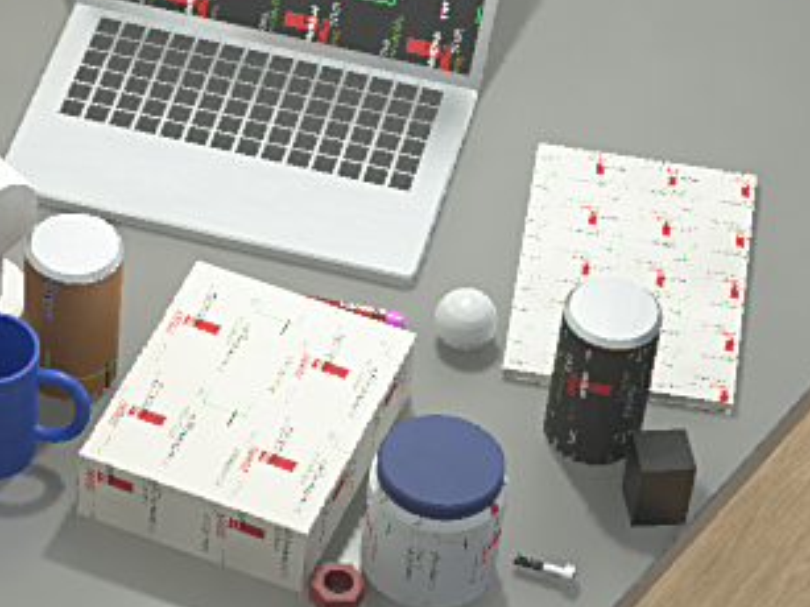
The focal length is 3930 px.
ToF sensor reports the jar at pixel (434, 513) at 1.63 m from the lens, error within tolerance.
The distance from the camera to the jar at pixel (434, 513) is 1.63 m.
